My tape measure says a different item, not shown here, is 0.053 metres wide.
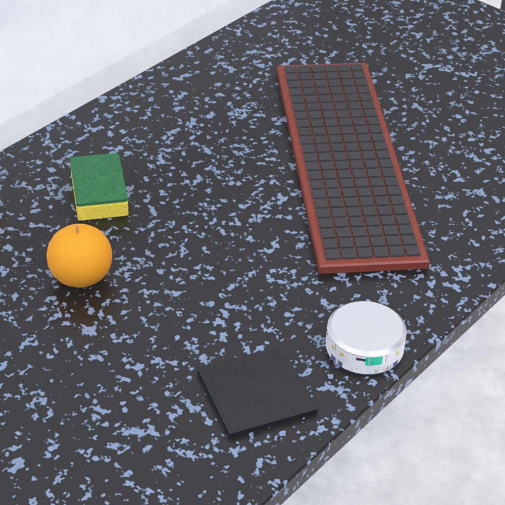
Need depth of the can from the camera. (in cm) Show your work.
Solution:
Actual size ≈ 8.3 cm
Endpoints: (326, 332), (404, 343)
Size in pixels = √((404 - 326)² + (343 - 332)²) = 79 px
Focal length ≈ 1210 px
Depth = focal length · actual size / size in pixels = 1210 · 8.3 / 79 = 127.1 cm
